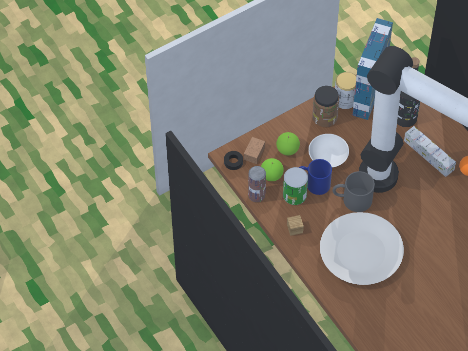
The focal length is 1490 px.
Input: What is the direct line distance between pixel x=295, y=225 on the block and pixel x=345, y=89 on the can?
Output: 1.6 ft
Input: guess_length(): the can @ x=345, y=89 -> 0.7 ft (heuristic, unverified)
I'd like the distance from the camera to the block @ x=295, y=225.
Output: 14.9 ft
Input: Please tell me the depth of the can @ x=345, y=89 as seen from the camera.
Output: 15.6 ft
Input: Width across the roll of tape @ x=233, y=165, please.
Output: 0.2 ft
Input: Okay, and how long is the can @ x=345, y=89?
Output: 0.4 ft
